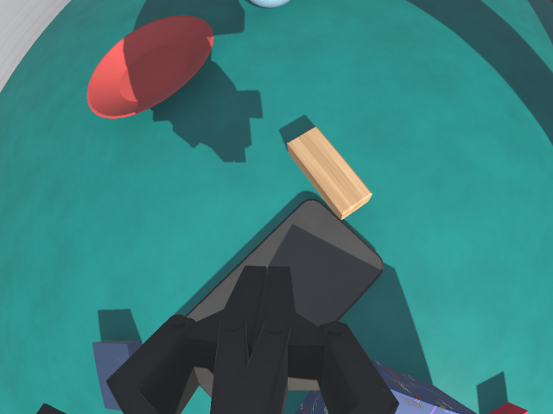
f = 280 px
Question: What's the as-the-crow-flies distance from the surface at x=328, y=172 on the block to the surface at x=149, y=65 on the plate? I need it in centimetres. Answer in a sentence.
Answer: Measured in 3D, the distance from the surface at x=328, y=172 on the block to the surface at x=149, y=65 on the plate is 23.7 cm.

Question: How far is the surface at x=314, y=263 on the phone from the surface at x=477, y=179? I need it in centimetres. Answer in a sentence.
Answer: The segment joining the surface at x=314, y=263 on the phone and the surface at x=477, y=179 has a length of 15.4 cm.

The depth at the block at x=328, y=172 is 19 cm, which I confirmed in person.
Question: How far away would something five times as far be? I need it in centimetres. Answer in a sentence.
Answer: It works out to 95 cm.

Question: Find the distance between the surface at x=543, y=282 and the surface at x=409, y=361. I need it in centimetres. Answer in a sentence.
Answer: The direct distance between the surface at x=543, y=282 and the surface at x=409, y=361 works out to 14.1 cm.

